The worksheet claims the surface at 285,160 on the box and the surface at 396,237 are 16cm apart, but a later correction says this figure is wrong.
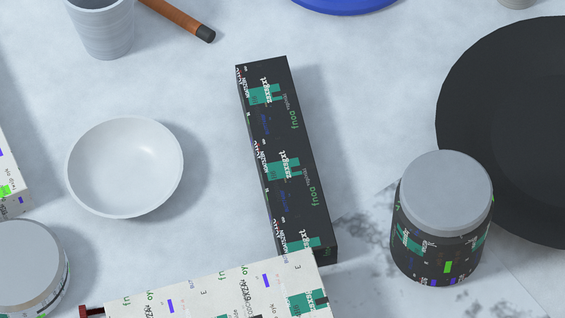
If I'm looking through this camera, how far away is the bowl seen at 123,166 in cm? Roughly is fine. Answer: 112
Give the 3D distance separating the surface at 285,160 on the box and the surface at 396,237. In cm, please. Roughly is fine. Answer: 12
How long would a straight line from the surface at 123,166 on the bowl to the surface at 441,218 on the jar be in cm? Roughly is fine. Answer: 30
